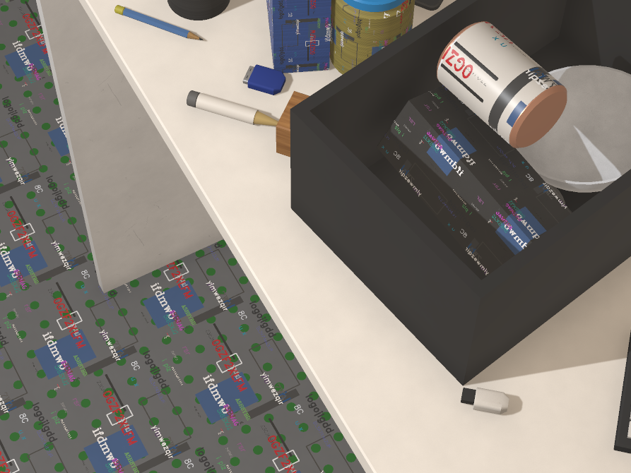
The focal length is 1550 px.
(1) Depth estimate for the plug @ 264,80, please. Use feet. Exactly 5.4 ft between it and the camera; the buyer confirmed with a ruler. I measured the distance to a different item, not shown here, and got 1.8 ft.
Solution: 5.4 ft.
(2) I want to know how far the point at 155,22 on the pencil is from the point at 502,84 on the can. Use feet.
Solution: 1.4 ft.
